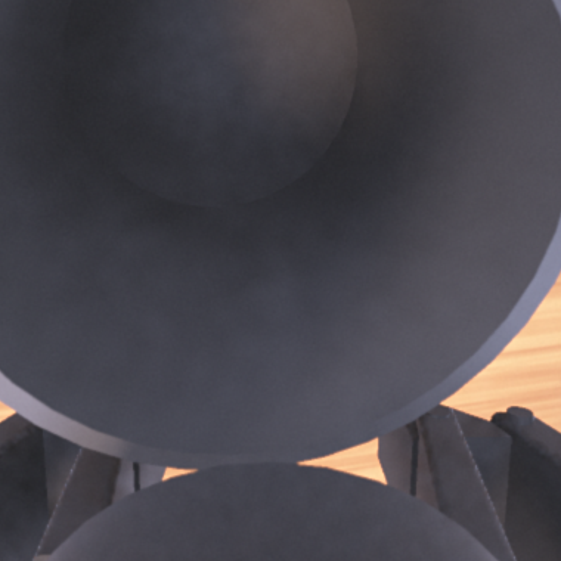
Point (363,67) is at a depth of 12.5 cm.
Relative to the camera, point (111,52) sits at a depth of 11.9 cm.
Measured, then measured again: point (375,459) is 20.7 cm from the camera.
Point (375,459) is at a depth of 20.7 cm.
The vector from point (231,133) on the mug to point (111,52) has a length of 3.2 cm.
